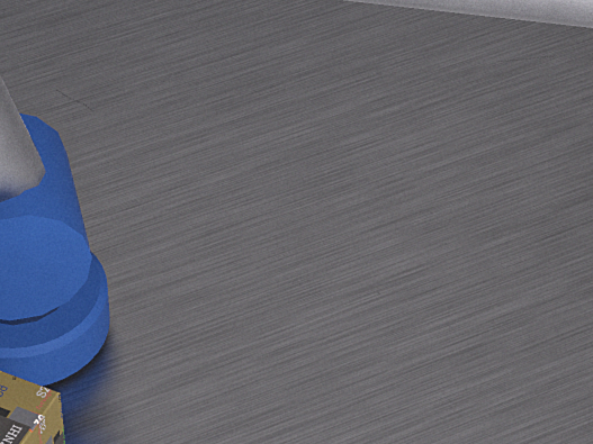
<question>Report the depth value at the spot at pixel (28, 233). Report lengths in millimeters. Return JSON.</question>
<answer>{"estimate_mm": 1076}</answer>
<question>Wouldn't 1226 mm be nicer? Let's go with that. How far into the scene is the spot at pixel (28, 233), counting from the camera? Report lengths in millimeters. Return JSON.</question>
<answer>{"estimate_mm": 1076}</answer>
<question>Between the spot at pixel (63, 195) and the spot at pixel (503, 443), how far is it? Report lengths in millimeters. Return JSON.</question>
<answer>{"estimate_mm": 284}</answer>
